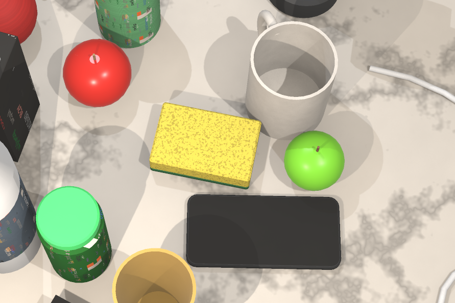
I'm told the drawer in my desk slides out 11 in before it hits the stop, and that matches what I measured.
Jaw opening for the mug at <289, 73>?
3.2 in
